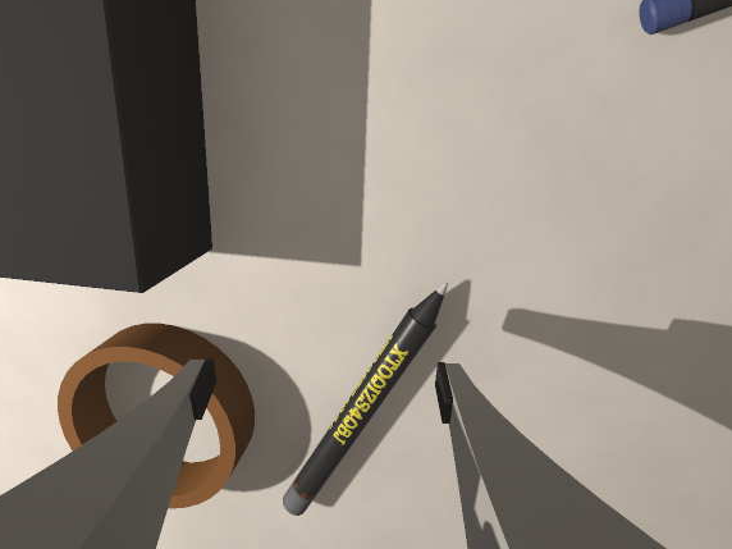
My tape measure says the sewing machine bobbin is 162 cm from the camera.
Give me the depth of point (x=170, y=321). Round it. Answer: 23 cm
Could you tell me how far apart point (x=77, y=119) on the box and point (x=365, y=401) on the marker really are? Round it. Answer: 15 cm
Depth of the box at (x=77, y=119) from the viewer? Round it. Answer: 15 cm
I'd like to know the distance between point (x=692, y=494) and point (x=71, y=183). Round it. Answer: 28 cm
